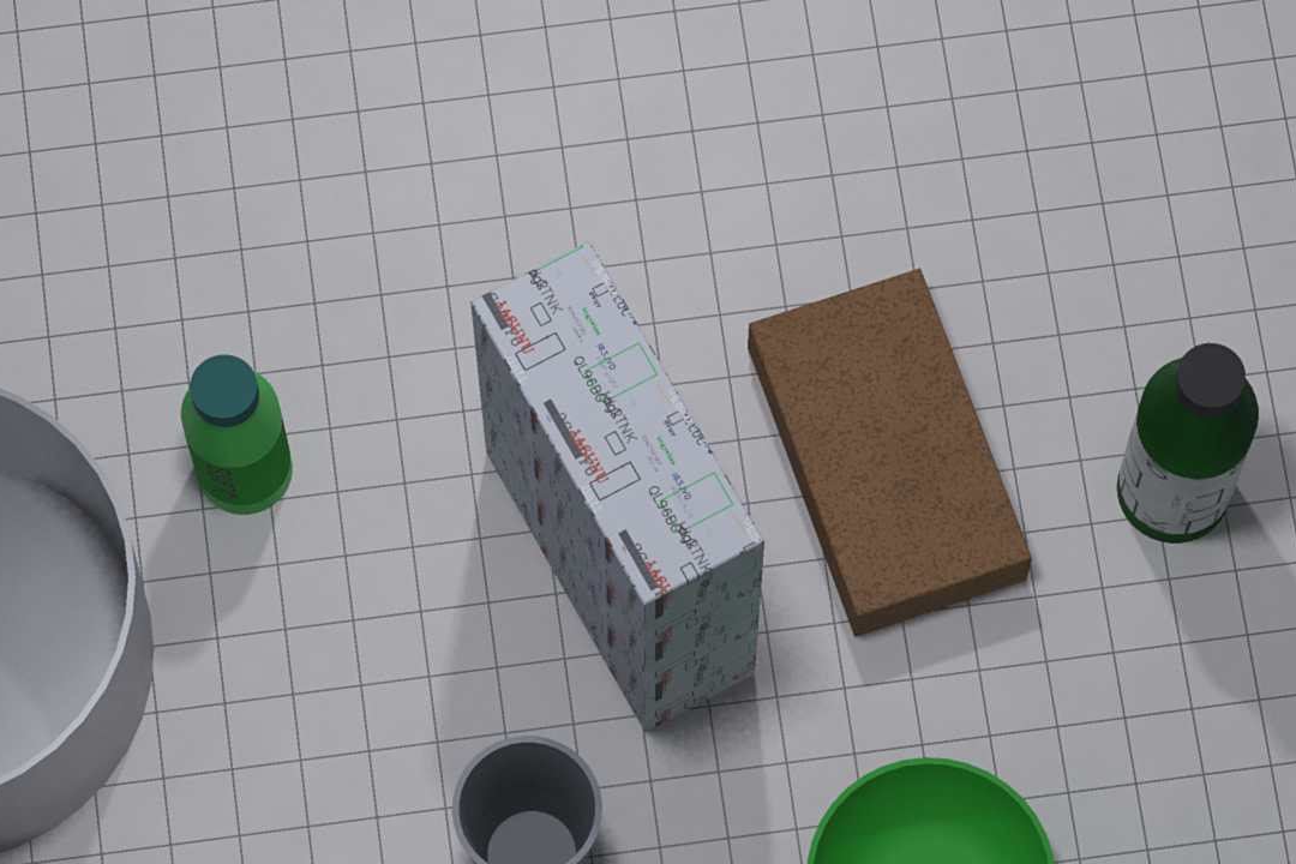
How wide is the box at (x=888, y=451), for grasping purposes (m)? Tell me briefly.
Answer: Roughly 0.09 m.
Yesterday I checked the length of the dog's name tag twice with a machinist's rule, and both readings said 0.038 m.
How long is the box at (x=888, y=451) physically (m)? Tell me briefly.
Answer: Probably 0.16 m.
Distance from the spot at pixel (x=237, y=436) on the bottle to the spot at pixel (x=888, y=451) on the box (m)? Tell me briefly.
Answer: It's about 0.3 m.
